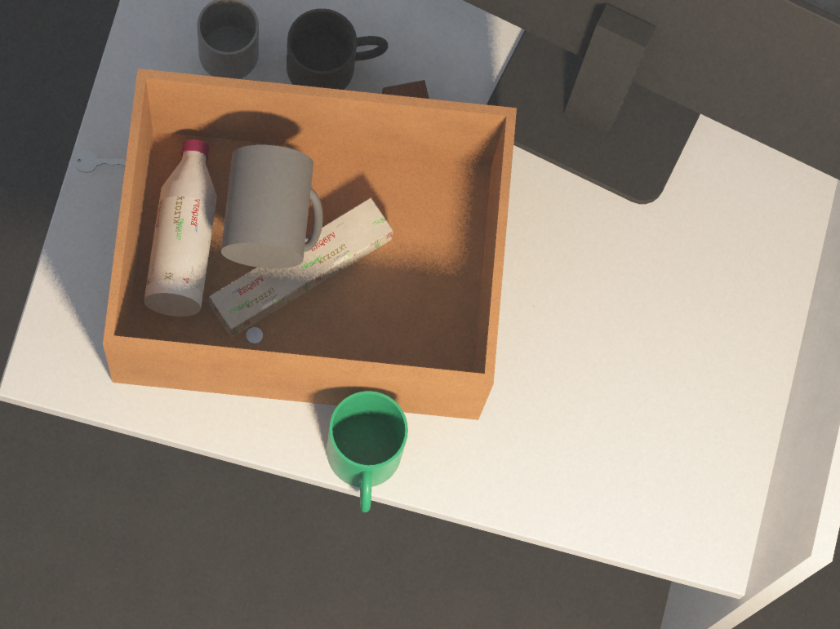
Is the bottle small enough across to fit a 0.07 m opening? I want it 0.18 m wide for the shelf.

yep

